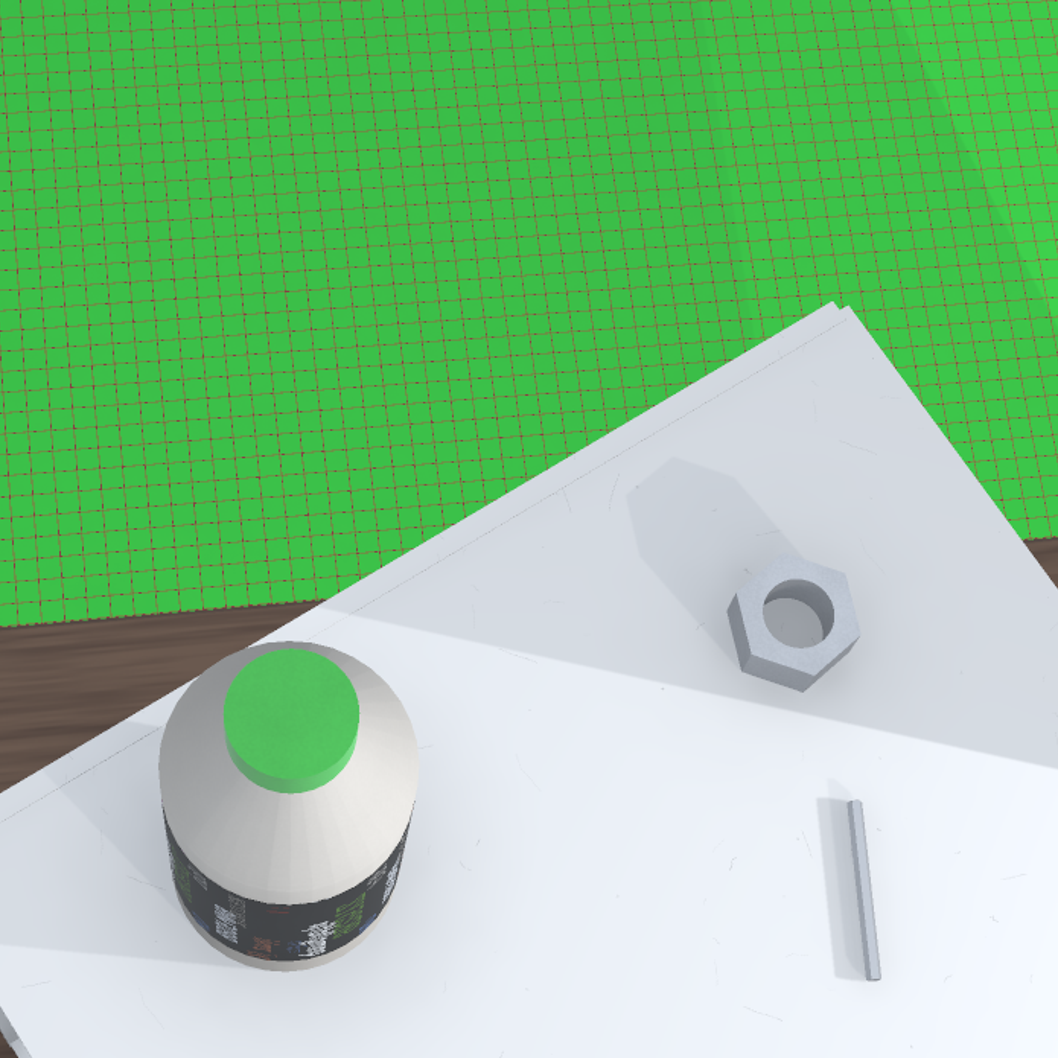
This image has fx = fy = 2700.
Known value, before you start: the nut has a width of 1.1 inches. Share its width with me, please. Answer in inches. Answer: 1.1 inches
